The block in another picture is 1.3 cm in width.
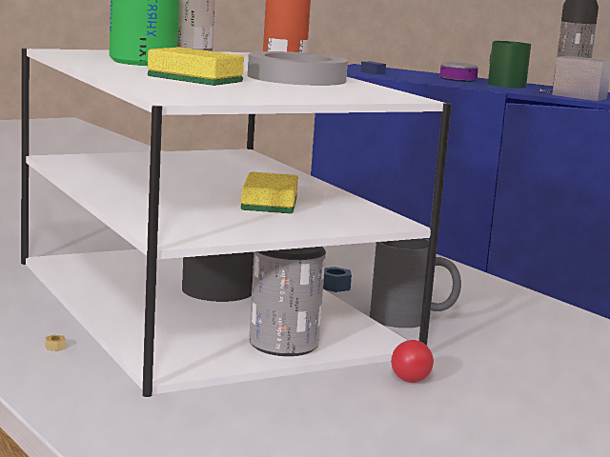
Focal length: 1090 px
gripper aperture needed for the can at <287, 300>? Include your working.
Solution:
Distance from the camera ≈ 112.7 cm
Endpoints: (252, 298), (321, 302)
Apparent span = √((321 - 252)² + (302 - 298)²) = 69 px
Real span = distance from the camera · apparent span / focal length = 112.7 · 69 / 1090 = 7.1 cm
